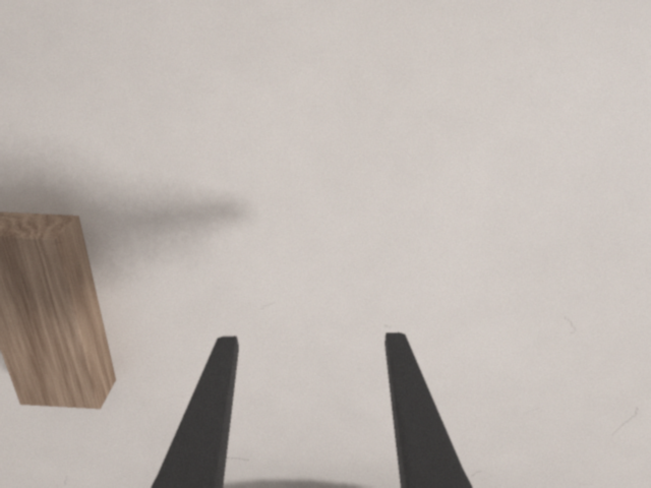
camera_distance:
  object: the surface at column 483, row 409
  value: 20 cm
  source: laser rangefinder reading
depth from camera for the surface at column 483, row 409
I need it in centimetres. The distance between the lens and the surface at column 483, row 409 is 20 cm.
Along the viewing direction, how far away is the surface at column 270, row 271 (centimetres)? The z-distance from the camera to the surface at column 270, row 271 is 17.3 cm.
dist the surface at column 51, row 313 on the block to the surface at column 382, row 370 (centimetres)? The surface at column 51, row 313 on the block and the surface at column 382, row 370 are 11.4 cm apart.
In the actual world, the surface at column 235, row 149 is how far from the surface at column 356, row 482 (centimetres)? The surface at column 235, row 149 and the surface at column 356, row 482 are 15.4 cm apart.
